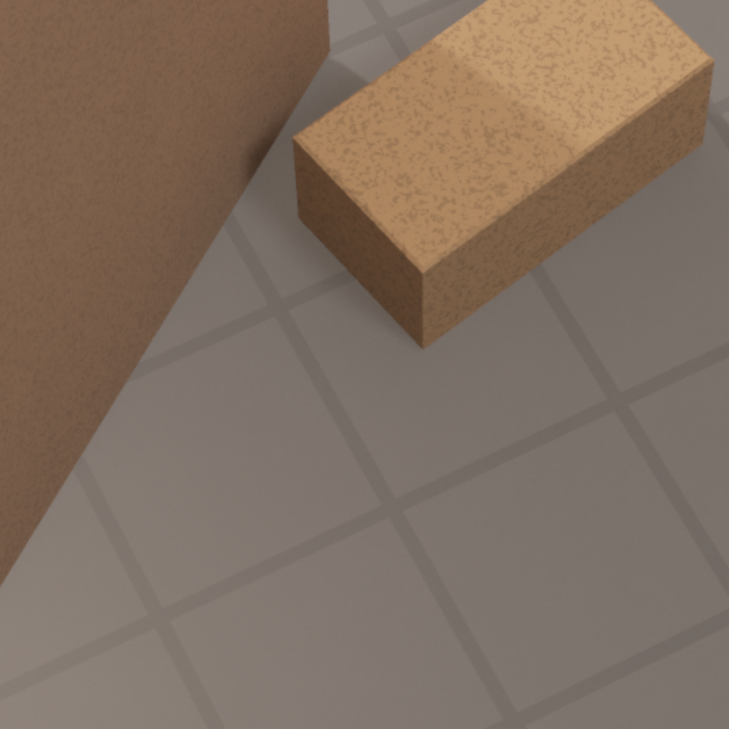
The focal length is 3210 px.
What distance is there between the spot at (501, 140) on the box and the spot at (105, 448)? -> 10.4 cm
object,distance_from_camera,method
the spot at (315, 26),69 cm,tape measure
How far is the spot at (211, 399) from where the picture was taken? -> 67 cm
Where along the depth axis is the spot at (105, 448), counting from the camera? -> 66.5 cm
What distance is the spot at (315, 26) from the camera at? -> 69 cm
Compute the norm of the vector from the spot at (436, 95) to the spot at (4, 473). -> 12.1 cm
